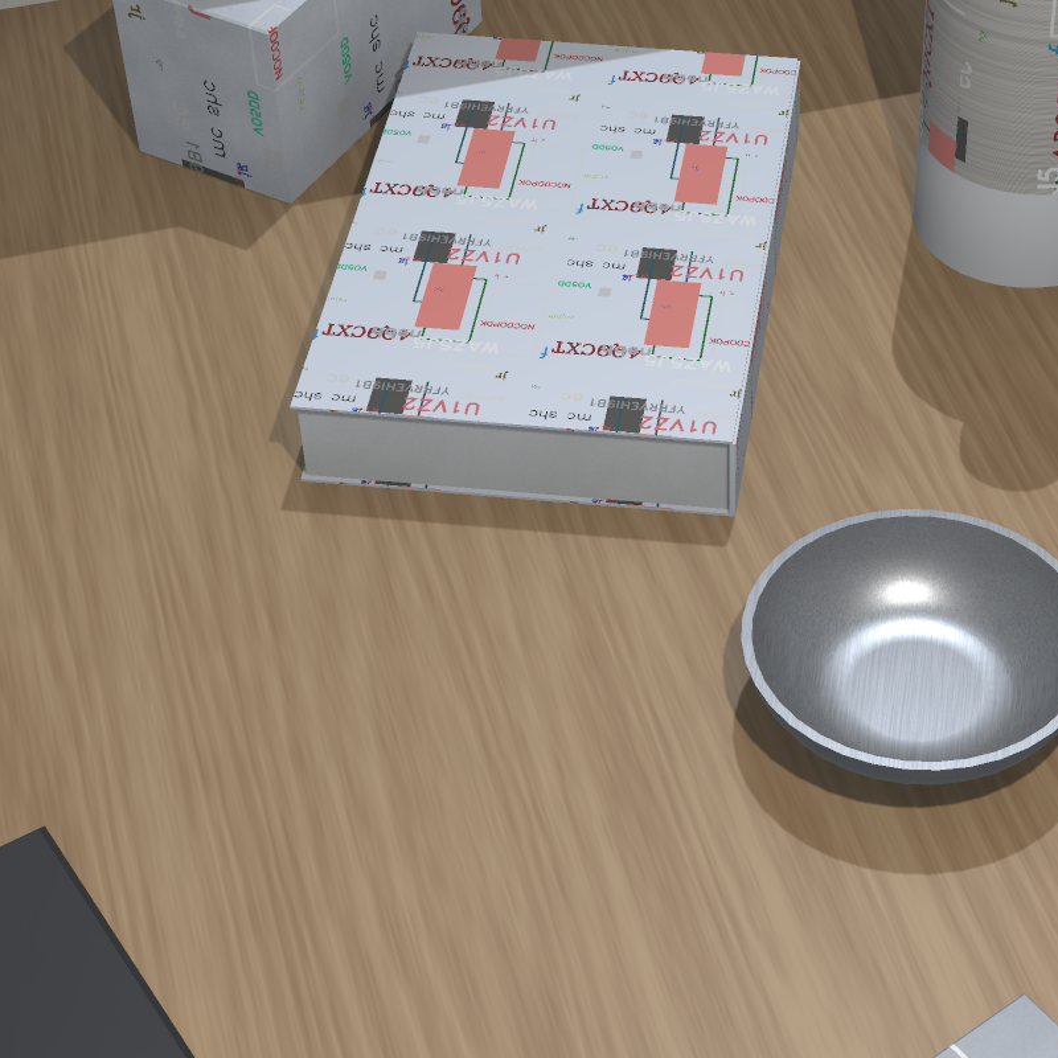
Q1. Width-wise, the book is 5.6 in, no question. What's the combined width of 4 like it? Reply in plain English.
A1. That comes to 22.4 in.

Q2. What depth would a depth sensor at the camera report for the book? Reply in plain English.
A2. 36.3 in.

